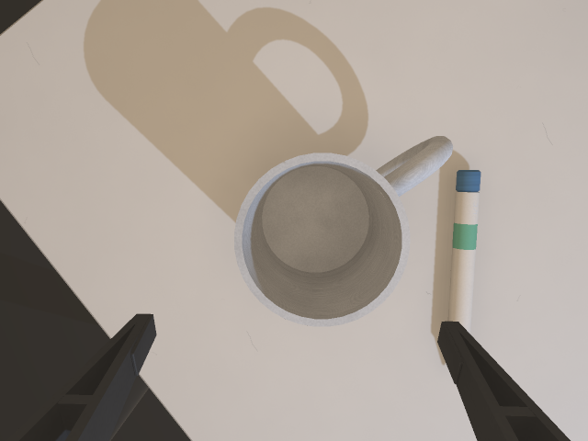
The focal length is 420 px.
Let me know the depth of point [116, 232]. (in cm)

24 centimetres

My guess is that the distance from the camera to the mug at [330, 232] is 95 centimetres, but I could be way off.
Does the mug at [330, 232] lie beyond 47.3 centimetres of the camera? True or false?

false

